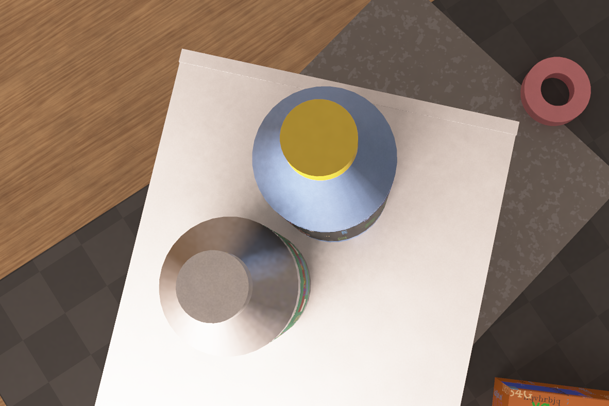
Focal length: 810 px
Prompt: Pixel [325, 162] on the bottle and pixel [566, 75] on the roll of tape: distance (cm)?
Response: 51.7

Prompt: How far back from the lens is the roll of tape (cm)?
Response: 77.1

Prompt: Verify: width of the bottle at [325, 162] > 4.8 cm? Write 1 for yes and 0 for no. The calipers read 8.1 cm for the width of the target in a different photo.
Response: 1

